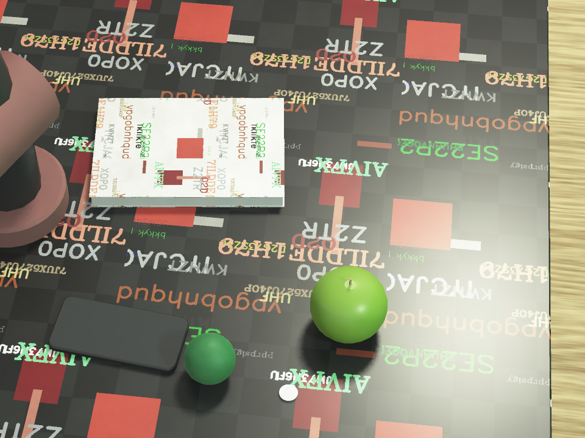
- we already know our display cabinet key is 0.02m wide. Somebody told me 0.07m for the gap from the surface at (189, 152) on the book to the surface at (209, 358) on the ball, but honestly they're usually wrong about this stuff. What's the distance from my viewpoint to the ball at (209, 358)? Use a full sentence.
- The z-distance from the camera to the ball at (209, 358) is 1.44m.
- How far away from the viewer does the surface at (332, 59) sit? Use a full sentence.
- The distance between the lens and the surface at (332, 59) is 1.77m.
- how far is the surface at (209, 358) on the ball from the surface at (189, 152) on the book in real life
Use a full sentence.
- Going straight from the surface at (189, 152) on the book to the surface at (209, 358) on the ball covers 0.3m.
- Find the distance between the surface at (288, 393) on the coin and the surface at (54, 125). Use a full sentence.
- A string stretched from the surface at (288, 393) on the coin to the surface at (54, 125) would measure 0.47m.
